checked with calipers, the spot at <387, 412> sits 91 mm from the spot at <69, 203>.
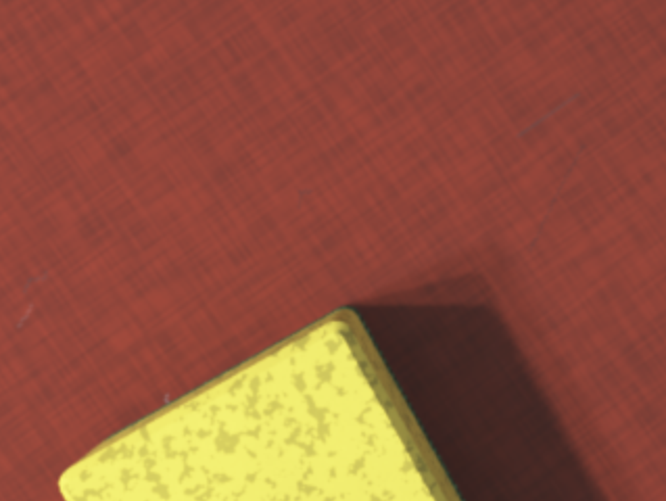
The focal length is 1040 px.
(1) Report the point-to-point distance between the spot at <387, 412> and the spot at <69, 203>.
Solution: 91 mm
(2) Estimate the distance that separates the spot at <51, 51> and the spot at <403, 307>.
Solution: Approximately 101 mm
